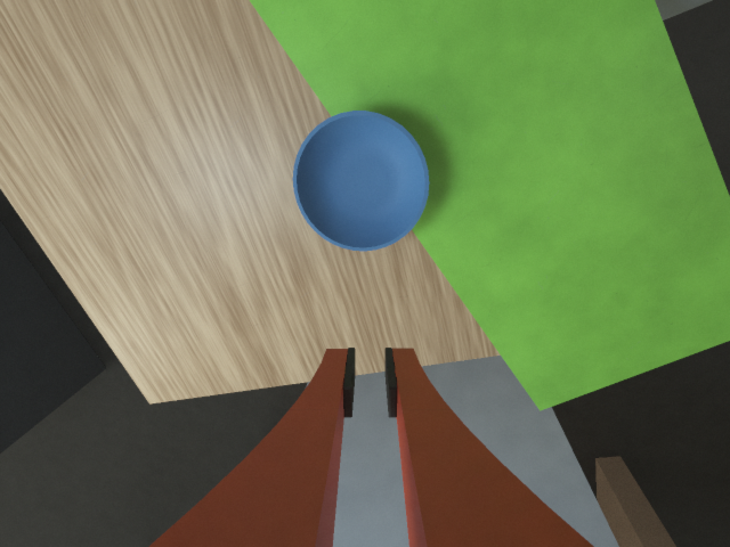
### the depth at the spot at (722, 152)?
The spot at (722, 152) has a depth from the camera of 82.4 cm.

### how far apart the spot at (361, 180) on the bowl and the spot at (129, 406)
The Euclidean distance from the spot at (361, 180) on the bowl to the spot at (129, 406) measures 179.3 cm.

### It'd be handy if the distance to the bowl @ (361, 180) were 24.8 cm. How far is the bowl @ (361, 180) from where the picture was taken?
The camera sees the bowl @ (361, 180) at a depth of 27.2 cm.

